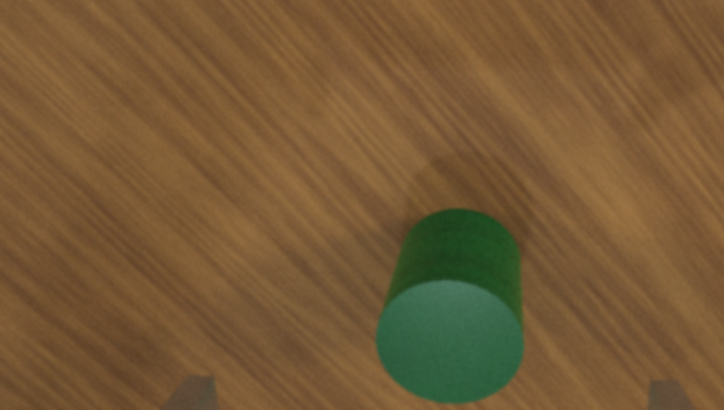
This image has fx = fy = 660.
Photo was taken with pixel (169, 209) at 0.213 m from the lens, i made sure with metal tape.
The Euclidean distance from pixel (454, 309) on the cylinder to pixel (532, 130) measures 0.055 m.
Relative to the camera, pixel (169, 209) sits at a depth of 0.213 m.
